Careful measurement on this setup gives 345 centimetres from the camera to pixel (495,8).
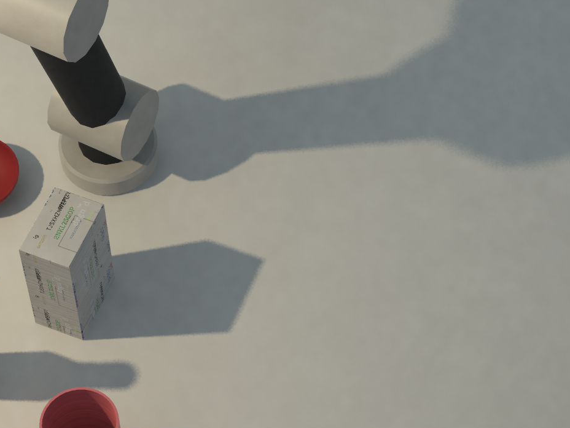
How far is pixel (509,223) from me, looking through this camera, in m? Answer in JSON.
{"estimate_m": 3.18}

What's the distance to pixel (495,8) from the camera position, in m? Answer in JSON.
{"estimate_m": 3.45}

